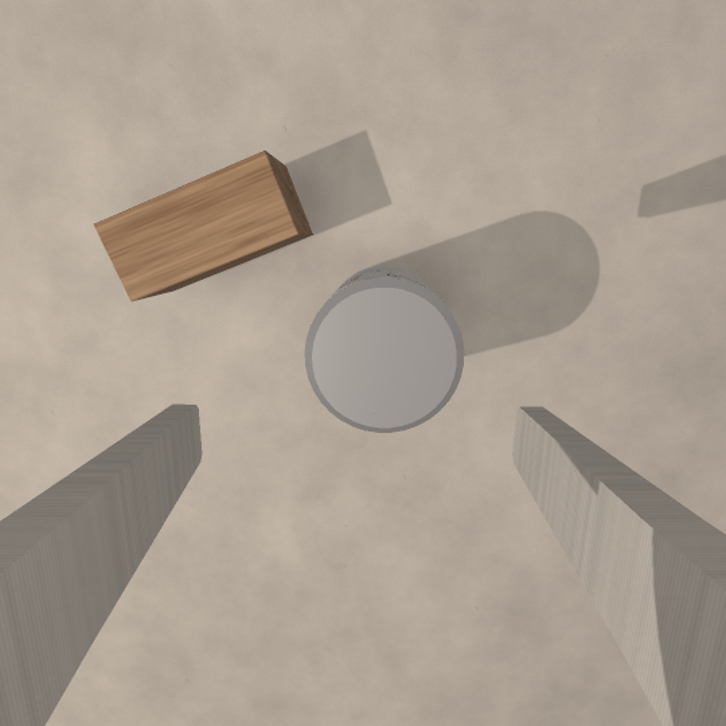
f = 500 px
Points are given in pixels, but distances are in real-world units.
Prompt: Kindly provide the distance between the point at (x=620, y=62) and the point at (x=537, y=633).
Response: roughly 0.397 m

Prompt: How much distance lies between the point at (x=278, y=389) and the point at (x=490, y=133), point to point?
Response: About 0.212 m, straight-line.

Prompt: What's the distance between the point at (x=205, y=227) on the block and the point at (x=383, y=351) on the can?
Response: 0.121 m or so.

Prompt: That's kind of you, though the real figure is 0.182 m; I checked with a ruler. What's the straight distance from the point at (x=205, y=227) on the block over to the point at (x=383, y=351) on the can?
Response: Straight line: 0.182 m.

